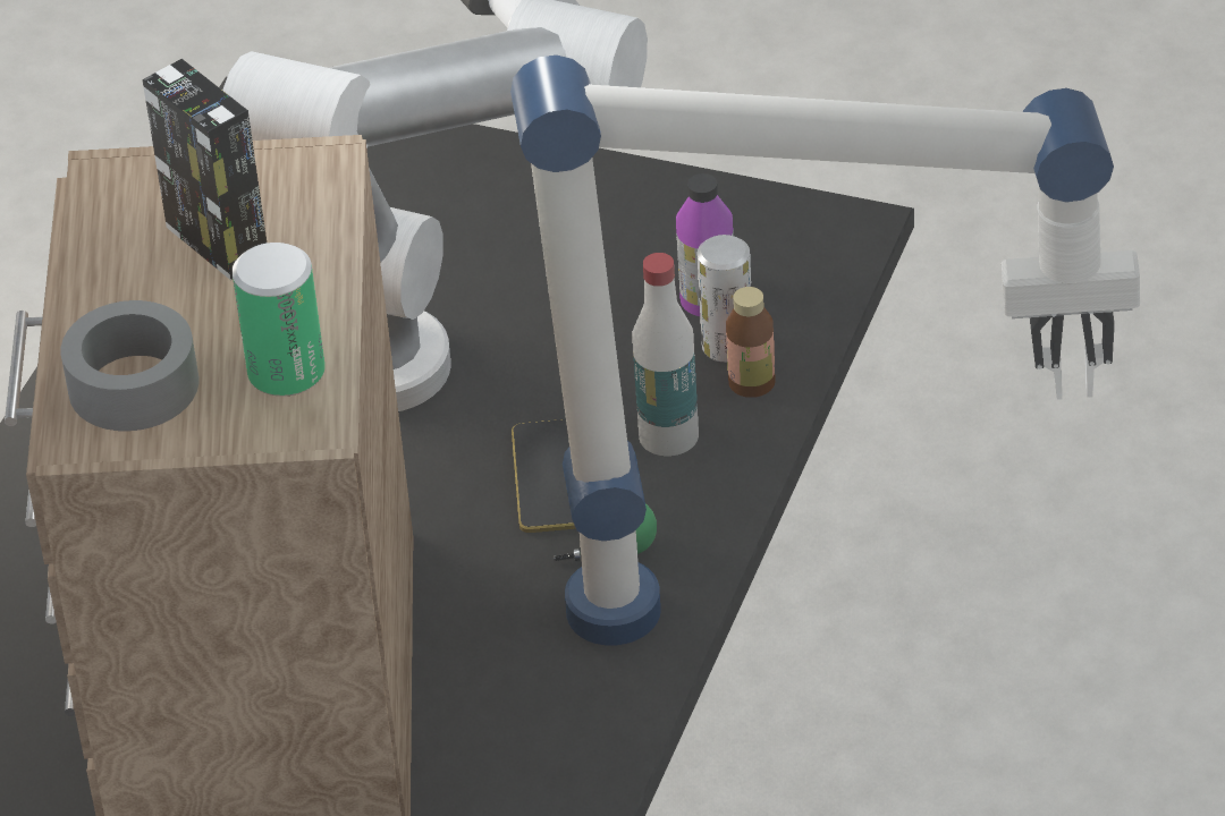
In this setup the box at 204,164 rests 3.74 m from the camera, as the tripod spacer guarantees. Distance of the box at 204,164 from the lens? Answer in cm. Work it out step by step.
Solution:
Distance ≈ 374.0 cm (as stated)
So the depth is 374.0 cm.
